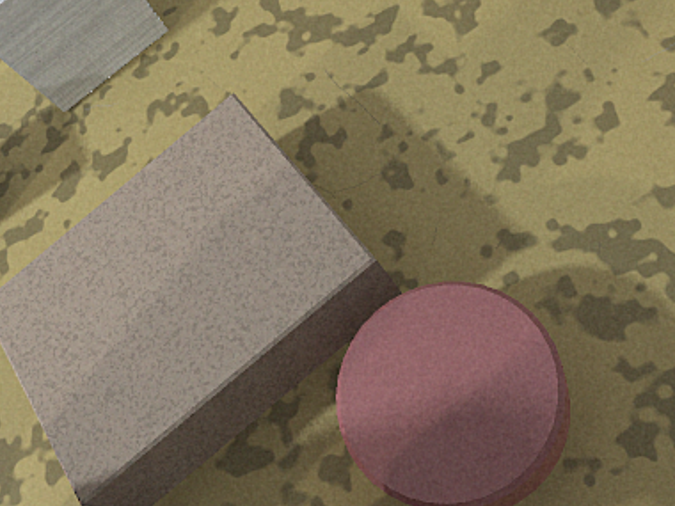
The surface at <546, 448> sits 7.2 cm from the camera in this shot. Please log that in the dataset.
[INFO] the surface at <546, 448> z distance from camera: 7.2 cm.
